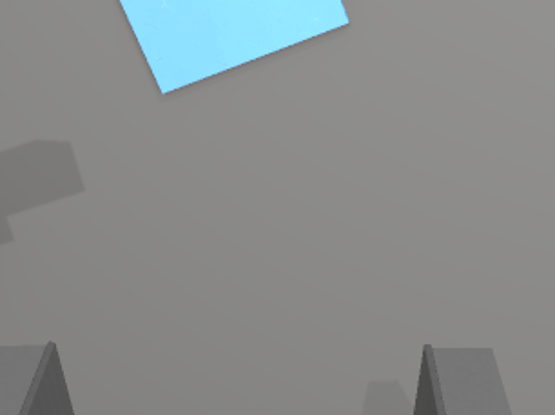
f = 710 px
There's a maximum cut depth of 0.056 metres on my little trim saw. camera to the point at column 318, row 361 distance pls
It's roughly 0.306 metres from the lens.
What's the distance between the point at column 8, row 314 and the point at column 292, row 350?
About 0.135 metres apart.
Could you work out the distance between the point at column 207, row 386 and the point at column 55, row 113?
Around 0.138 metres, point to point.
